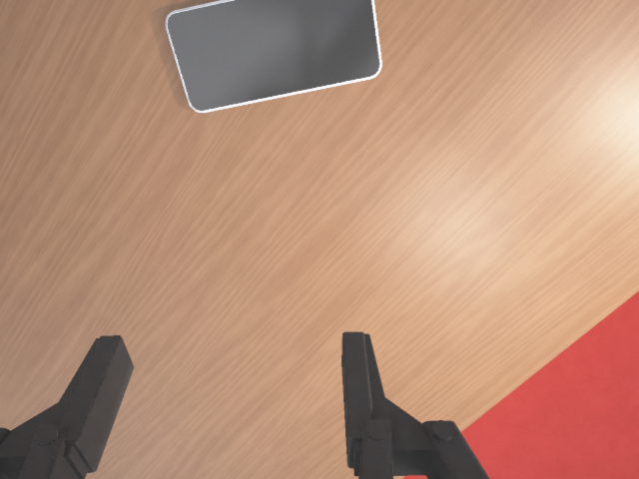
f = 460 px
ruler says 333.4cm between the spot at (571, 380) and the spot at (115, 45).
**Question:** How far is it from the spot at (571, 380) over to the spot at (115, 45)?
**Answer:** 333.4cm

